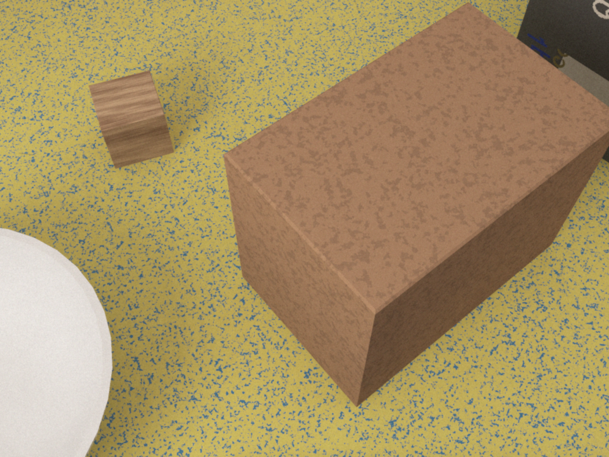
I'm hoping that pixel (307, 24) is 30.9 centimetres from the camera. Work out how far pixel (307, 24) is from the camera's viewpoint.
Approximately 36.2 centimetres.
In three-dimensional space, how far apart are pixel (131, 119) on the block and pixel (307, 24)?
Approximately 11.4 centimetres.
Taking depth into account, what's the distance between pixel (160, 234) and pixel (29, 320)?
Approximately 6 centimetres.
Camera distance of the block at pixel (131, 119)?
Approximately 29.6 centimetres.
